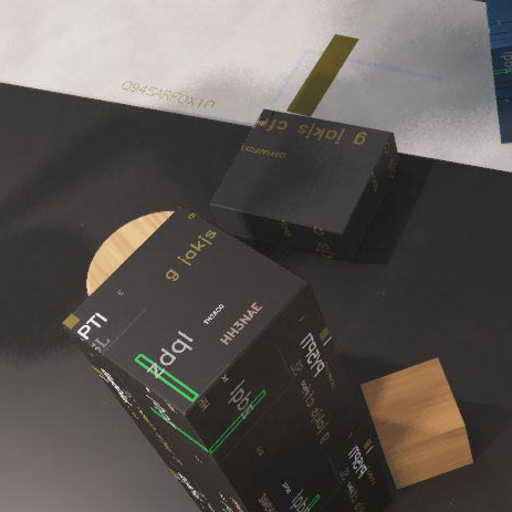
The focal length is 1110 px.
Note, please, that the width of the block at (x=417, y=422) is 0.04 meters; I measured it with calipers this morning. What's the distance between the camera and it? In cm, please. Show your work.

Actual size ~ 4.0 cm (given)
Opposite edges: (378, 437), (457, 409)
Size in pixels = sqrt((457 - 378)**2 + (437 - 409)**2) = 84 px
Depth = focal length * actual size / size in pixels = 1110 * 4.0 / 84 = 52.9 cm
